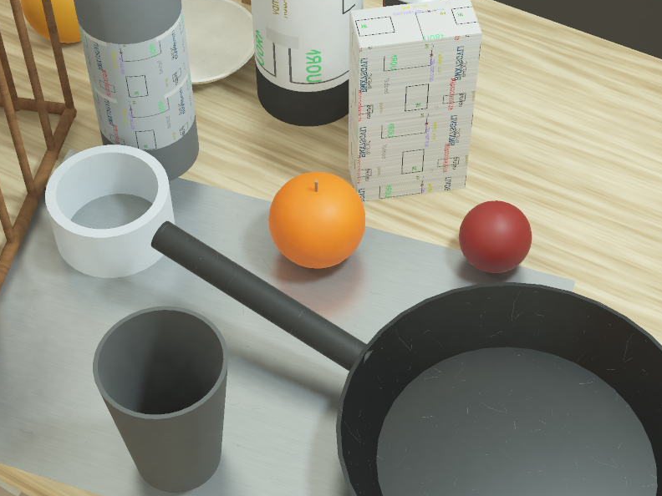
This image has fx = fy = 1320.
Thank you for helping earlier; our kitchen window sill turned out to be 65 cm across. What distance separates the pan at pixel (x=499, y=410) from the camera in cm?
90.8
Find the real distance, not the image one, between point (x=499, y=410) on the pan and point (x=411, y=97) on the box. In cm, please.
23.1
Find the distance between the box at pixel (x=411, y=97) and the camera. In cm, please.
95
